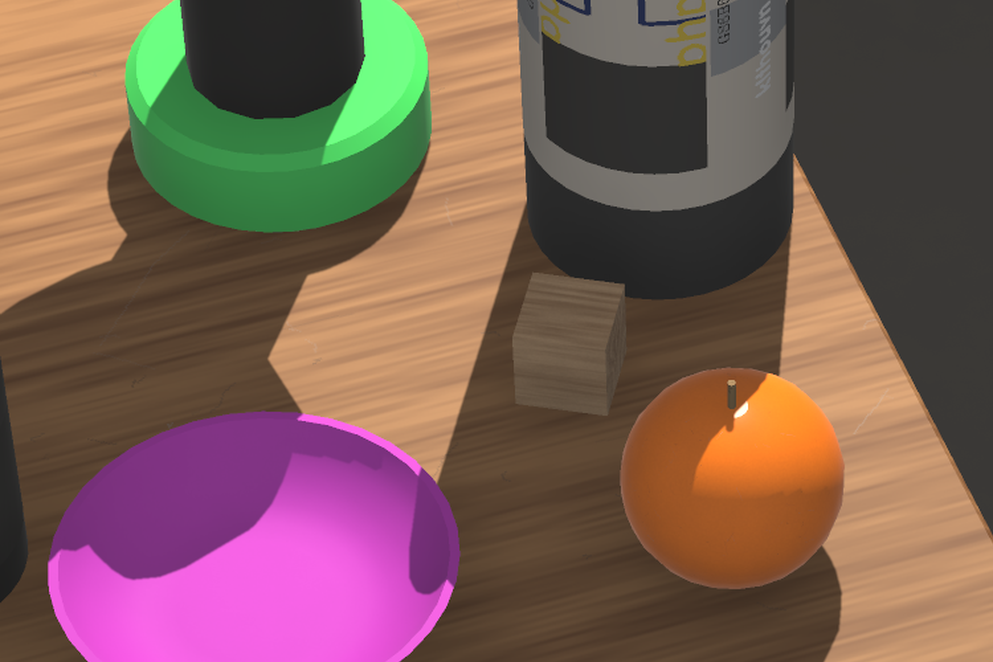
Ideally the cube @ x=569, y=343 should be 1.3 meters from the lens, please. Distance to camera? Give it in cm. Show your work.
Actual size ≈ 3.7 cm
Opposite edges: (512, 336), (625, 351)
Apparent size = √((625 - 512)² + (351 - 336)²) = 114 px
Focal length ≈ 5250 px
Distance from the camera = focal length × actual size / apparent size = 5250 × 3.7 / 114 = 170.4 cm
